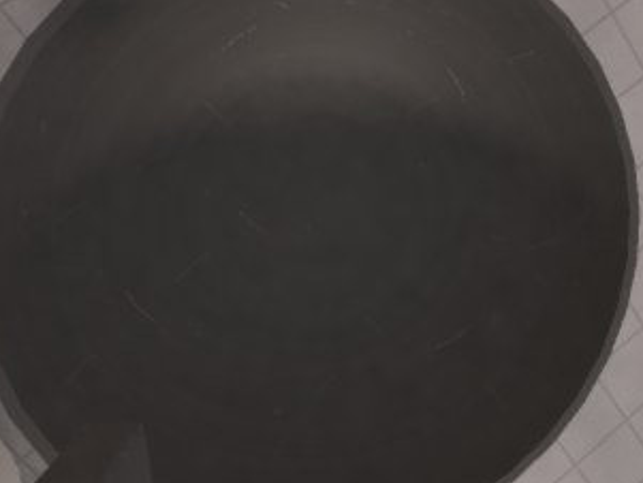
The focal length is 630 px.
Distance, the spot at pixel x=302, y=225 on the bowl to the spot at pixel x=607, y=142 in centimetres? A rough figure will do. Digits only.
10
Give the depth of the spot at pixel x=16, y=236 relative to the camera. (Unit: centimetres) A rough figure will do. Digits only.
15
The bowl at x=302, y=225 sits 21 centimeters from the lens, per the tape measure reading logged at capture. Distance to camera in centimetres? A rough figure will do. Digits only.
21
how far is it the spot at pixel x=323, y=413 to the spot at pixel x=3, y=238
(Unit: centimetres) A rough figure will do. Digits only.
10
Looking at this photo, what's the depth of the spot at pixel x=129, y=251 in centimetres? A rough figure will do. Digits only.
19
